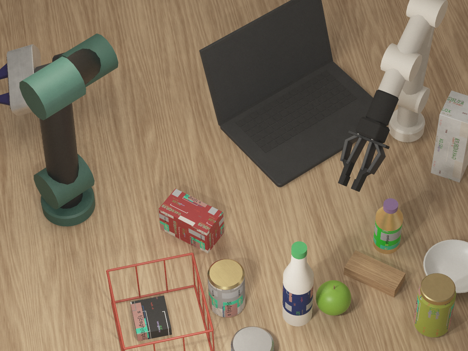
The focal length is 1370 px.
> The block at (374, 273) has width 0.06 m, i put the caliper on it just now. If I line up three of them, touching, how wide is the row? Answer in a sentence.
Going by the figure you gave, it's 0.18 m.
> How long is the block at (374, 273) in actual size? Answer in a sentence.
The longest visible dimension of the block at (374, 273) is 0.13 m.
